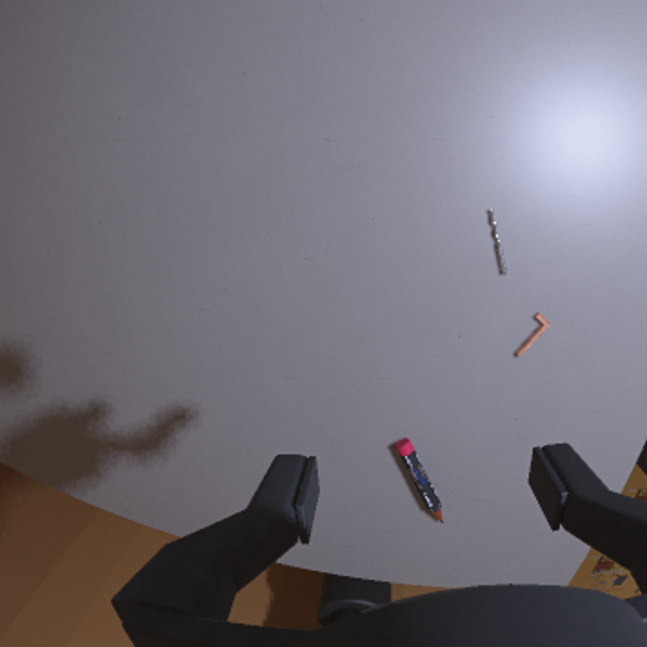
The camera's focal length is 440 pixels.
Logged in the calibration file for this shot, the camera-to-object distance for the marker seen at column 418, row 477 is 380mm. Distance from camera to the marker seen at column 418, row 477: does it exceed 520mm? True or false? False
